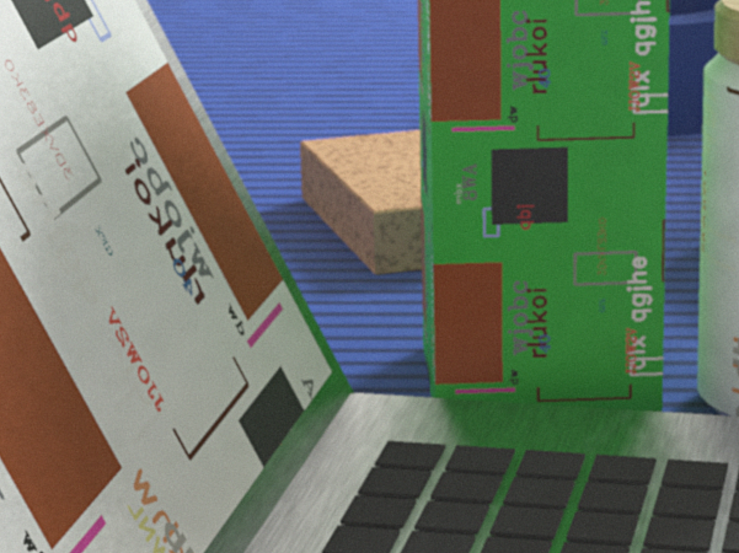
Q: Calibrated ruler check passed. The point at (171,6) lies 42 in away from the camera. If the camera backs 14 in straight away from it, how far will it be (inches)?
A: 56 in
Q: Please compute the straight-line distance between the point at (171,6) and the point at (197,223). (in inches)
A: 22.1 in
